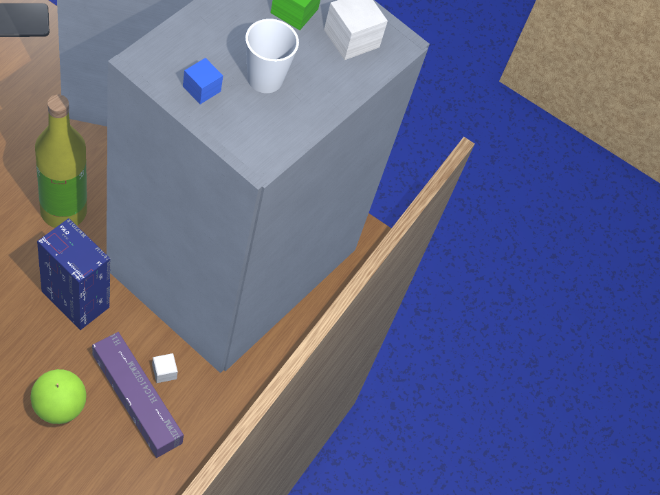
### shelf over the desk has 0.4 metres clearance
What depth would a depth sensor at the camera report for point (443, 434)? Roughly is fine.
Approximately 2.8 metres

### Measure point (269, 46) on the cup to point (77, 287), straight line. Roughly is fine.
Approximately 0.5 metres

